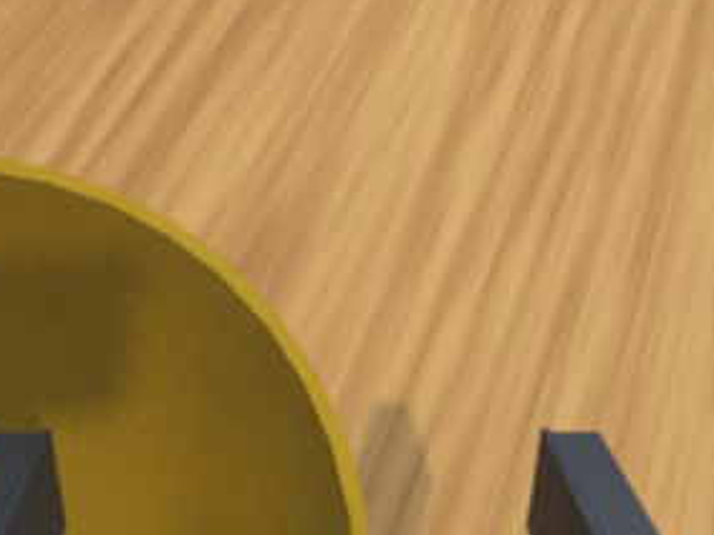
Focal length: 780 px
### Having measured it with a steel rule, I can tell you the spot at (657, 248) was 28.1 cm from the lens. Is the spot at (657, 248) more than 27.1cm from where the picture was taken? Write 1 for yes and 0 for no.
1

